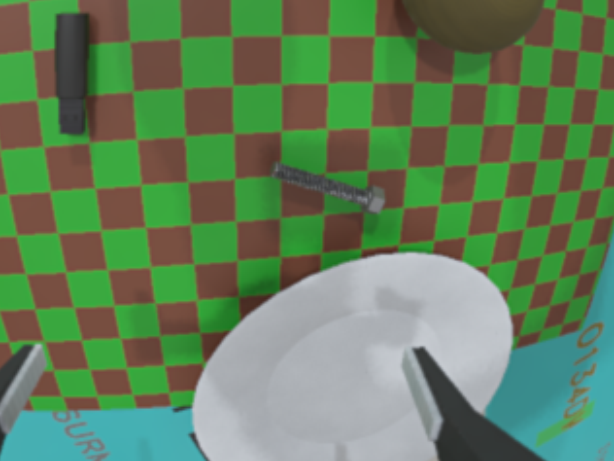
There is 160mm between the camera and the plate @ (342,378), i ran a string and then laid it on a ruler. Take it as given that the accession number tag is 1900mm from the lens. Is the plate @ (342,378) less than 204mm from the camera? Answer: yes
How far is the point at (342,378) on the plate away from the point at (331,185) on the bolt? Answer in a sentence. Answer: It comes to 70mm.
